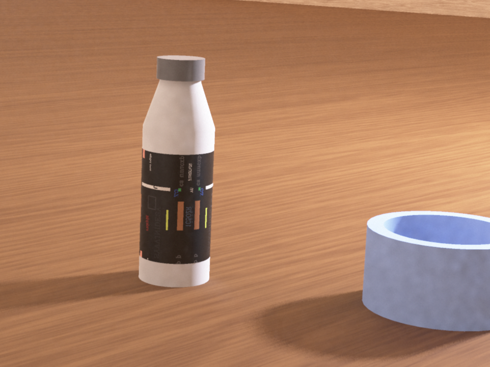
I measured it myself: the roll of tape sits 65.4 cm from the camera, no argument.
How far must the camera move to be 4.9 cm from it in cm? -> 60.5 cm.
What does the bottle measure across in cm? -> Approx. 4.4 cm.
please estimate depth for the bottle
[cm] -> Approx. 71.1 cm.
